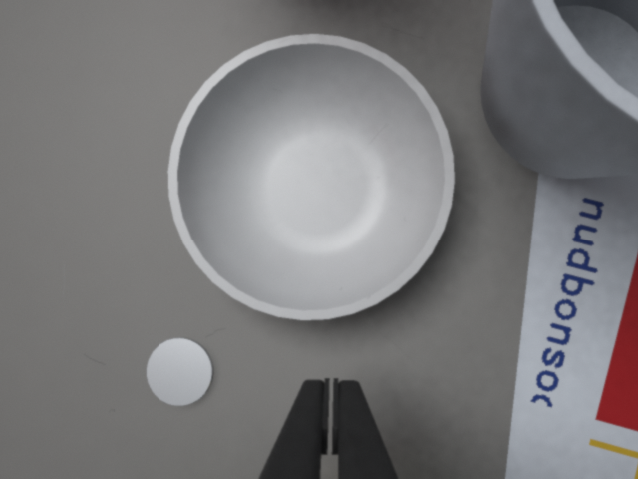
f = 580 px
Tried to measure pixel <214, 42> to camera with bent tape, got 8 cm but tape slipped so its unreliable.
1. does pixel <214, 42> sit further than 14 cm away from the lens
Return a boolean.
true
